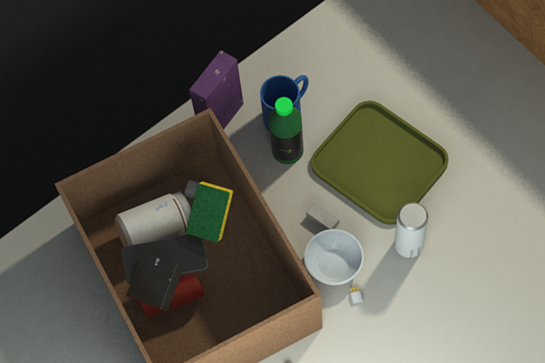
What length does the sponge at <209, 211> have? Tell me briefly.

0.09 m, roughly.

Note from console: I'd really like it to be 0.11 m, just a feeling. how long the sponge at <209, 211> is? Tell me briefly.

Looks like 0.09 m.

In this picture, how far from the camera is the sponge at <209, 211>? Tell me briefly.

Maybe 2.08 m.

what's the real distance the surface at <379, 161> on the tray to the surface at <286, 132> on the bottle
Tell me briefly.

Somewhere around 0.21 m.

